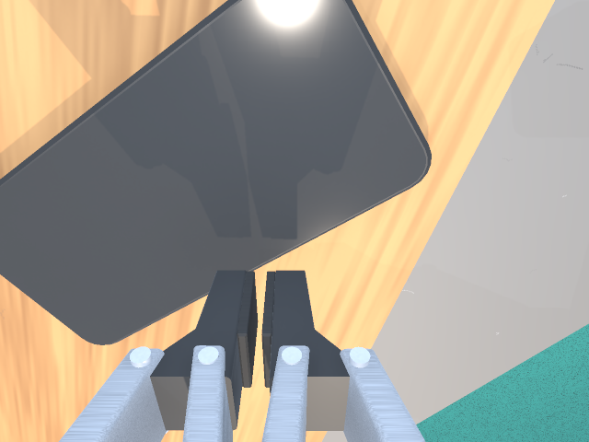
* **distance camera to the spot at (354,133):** 12.4cm
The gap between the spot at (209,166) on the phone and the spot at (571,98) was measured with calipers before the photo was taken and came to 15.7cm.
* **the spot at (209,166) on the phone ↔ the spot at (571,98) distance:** 15.7cm
